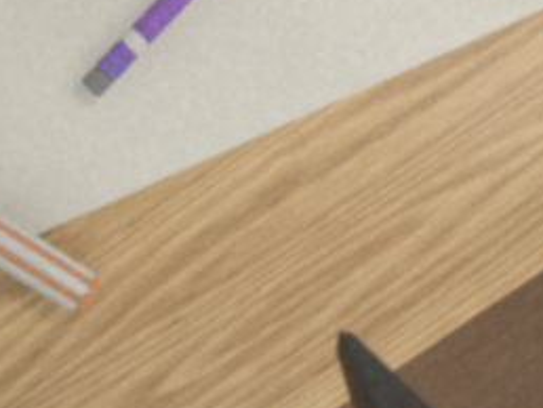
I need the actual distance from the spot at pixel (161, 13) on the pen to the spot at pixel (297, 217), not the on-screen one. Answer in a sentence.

The vector from the spot at pixel (161, 13) on the pen to the spot at pixel (297, 217) has a length of 9.6 cm.

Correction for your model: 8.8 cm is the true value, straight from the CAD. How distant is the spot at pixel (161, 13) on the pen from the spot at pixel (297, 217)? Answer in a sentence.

Measured point to point, the spot at pixel (161, 13) on the pen and the spot at pixel (297, 217) are 8.8 cm apart.

